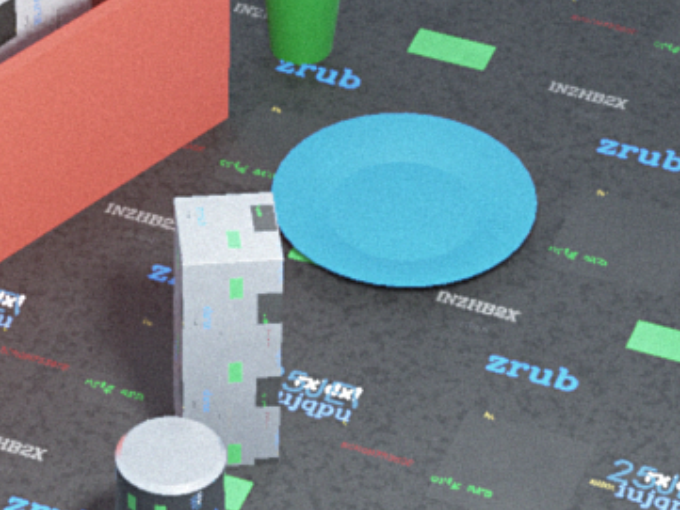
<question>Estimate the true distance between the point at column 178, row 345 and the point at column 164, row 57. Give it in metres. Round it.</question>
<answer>Approximately 0.3 meters.</answer>
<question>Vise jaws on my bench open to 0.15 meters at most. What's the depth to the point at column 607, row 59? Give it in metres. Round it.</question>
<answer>Approximately 3.4 meters.</answer>
